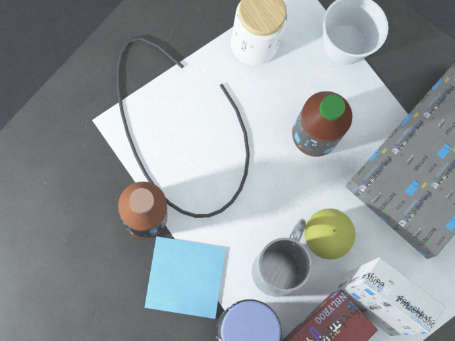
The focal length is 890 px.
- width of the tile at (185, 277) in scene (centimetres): 9.4
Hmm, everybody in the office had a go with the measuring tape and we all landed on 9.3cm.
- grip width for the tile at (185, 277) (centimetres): 9.3
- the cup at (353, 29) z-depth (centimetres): 127.8
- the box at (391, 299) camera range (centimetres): 99.5
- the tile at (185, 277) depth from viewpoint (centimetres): 117.1
